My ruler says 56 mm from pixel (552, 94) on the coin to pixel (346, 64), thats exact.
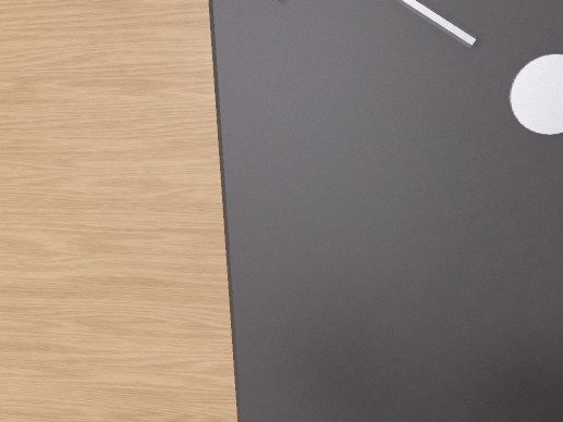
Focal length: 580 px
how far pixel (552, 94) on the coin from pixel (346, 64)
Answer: 56 mm.
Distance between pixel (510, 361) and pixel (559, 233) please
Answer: 42 mm.
